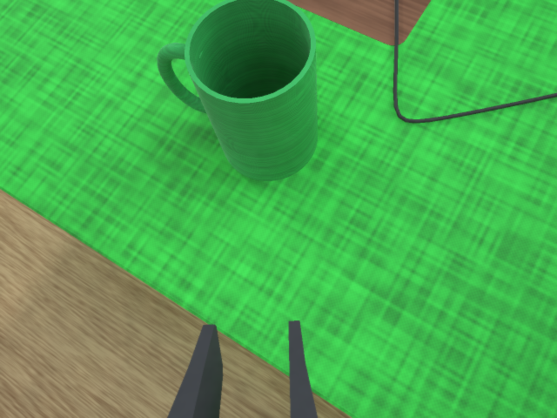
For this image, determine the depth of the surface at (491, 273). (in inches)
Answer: 12.9 in
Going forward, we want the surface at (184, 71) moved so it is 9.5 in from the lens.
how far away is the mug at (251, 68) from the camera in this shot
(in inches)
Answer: 13.9 in
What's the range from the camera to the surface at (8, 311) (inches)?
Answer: 38.8 in
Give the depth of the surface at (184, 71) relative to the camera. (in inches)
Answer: 16.2 in
